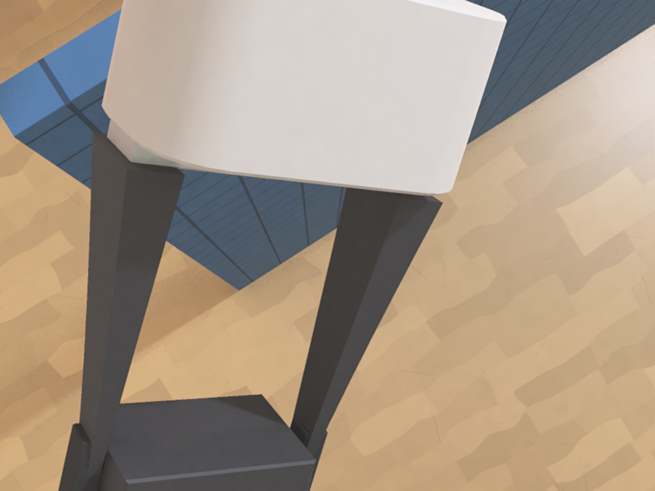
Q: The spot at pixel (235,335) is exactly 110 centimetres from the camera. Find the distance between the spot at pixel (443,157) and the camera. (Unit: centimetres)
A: 21.5 centimetres.
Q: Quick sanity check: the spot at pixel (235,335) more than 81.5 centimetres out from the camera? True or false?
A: True.
